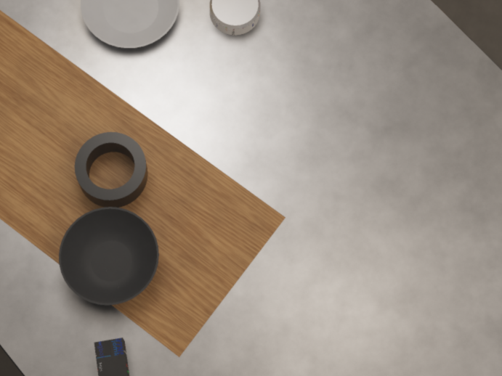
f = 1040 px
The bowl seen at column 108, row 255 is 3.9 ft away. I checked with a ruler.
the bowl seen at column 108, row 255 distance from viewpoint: 3.9 ft
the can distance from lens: 4.1 ft
